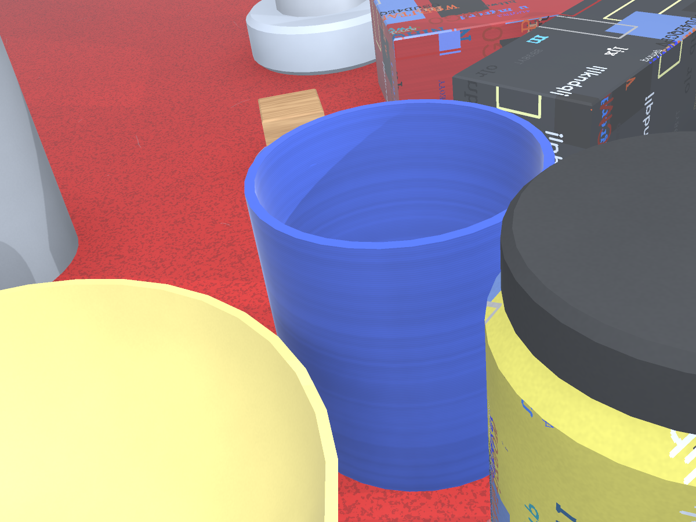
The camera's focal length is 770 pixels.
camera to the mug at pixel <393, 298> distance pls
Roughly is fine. 20 cm
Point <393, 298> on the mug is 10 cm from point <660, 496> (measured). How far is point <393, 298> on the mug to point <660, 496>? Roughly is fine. 10 cm
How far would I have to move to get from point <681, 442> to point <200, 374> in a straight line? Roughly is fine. 17 cm
